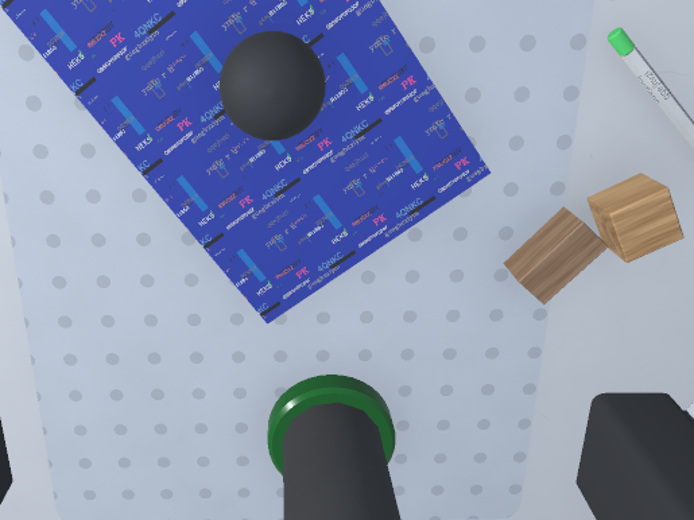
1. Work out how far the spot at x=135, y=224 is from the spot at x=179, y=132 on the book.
7.2 cm
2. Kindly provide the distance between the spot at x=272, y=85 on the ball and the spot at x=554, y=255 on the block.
20.5 cm
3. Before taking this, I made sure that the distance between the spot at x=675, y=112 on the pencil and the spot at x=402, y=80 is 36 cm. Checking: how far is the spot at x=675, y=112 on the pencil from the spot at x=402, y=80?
36 cm
